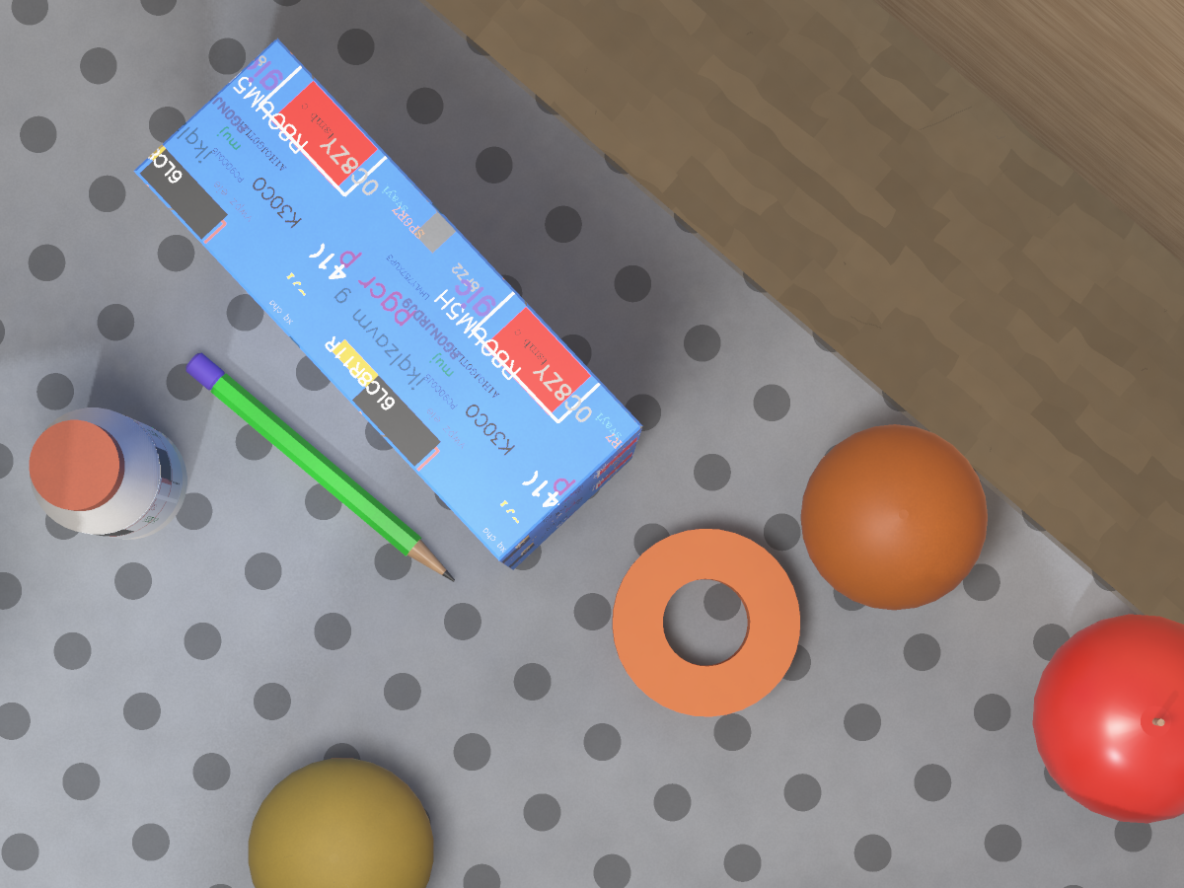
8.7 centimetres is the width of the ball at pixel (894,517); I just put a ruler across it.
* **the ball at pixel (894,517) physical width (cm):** 8.7
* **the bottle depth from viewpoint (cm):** 135.8
